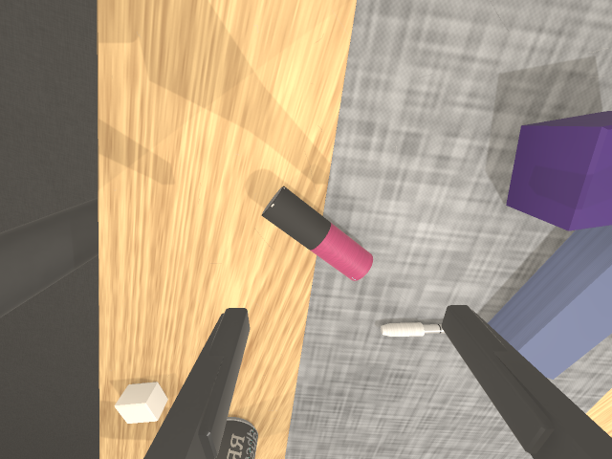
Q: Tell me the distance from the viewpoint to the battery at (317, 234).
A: 131 mm
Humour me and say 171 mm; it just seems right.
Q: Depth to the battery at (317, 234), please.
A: 131 mm
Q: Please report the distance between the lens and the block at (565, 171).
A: 108 mm
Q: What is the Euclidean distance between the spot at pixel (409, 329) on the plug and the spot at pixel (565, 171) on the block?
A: 129 mm
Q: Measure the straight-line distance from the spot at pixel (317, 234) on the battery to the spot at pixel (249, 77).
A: 87 mm
